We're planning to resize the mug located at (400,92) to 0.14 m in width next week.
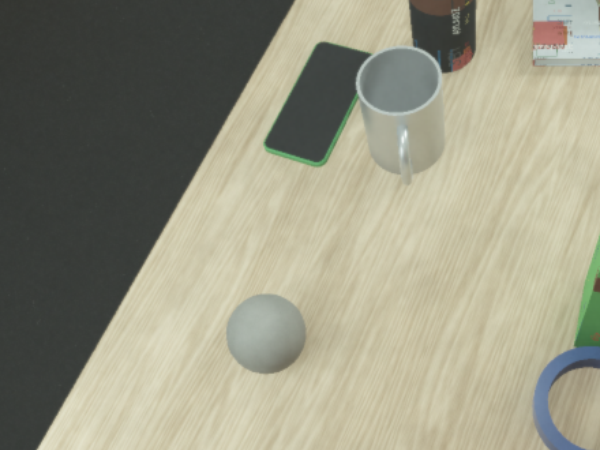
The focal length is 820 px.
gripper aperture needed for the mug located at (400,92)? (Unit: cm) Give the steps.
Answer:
Distance: about 74.6 cm
Opposite edges: (363, 117), (443, 113)
Span in the image = sqrt((443 - 363)^2 + (117 - 113)^2) = 80 px
Real span = distance * span in the image / focal length = 74.6 * 80 / 820 = 7.3 cm
